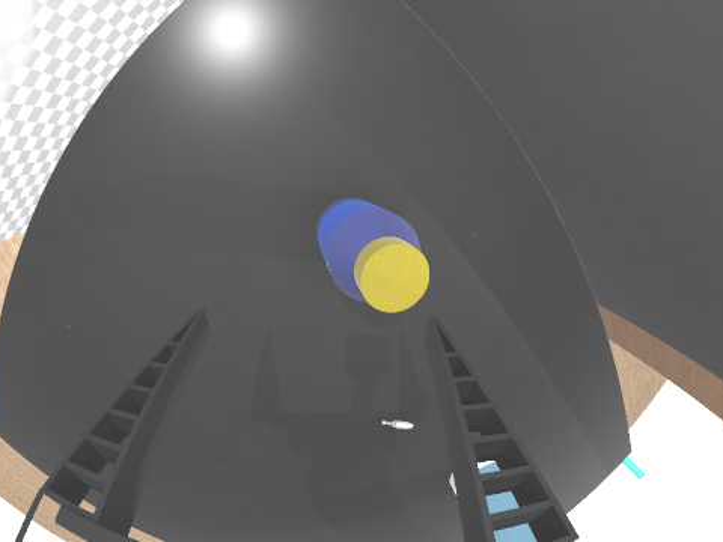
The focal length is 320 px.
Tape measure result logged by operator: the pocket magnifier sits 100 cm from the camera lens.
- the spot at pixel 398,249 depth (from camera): 13 cm
